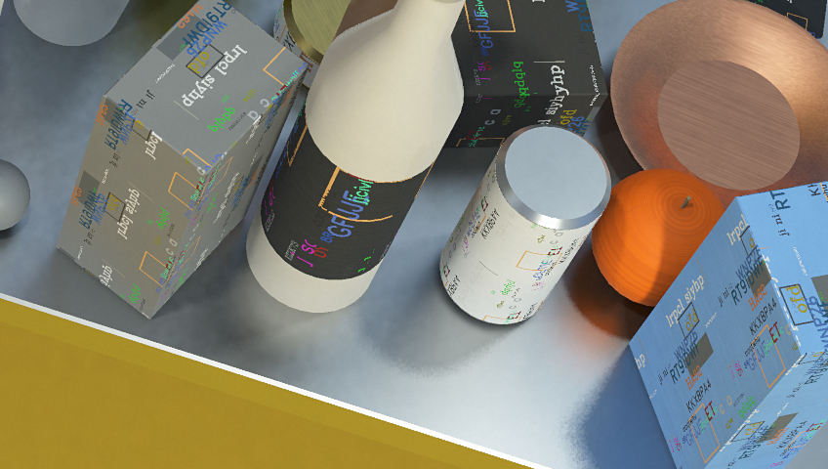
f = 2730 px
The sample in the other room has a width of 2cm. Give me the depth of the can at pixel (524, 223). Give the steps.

Real span ≈ 6.5 cm
Endpoints: (474, 192), (573, 256)
Span in the image = √((573 − 474)² + (256 − 192)²) = 118 px
Depth = focal length × real span / span in the image = 2730 × 6.5 / 118 = 150.4 cm
